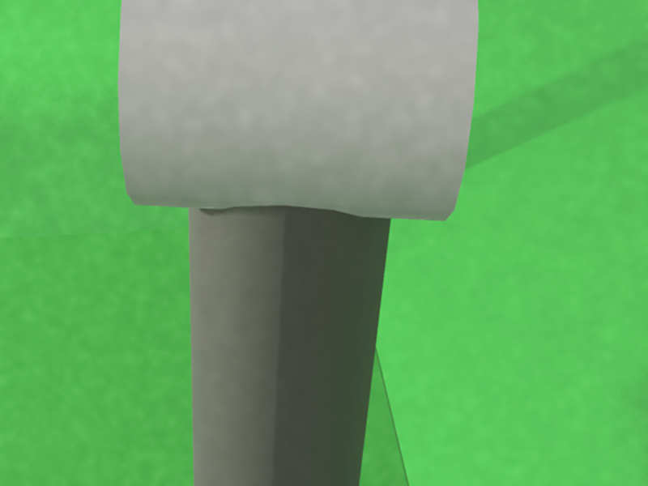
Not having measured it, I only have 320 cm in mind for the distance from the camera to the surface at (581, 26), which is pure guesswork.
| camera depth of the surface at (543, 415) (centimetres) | 181.1 |
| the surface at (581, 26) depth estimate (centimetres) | 267.7 |
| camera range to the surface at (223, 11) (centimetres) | 35 |
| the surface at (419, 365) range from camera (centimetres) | 187.2 |
